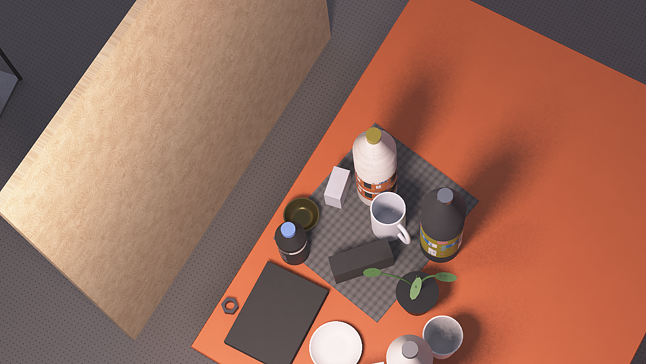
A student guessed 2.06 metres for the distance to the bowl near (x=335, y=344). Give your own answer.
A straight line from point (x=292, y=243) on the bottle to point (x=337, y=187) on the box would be 0.18 metres long.
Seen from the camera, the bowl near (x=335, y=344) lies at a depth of 2.4 metres.
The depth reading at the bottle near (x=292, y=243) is 2.35 metres.
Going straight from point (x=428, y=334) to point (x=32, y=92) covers 1.55 metres.
